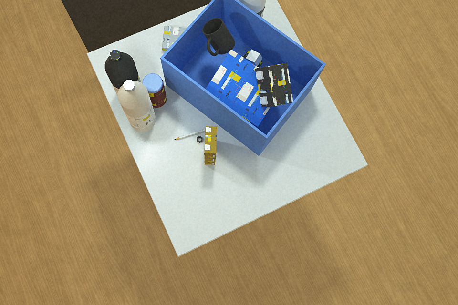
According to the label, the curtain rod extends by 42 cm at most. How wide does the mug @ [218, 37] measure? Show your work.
Depth ≈ 150.6 cm
Opposite edges: (206, 43), (228, 30)
Span in pixels = √((228 - 206)² + (43 - 30)²) = 26 px
Focal length ≈ 490 px
Actual span = depth · span in pixels / focal length = 150.6 · 26 / 490 = 8.0 cm
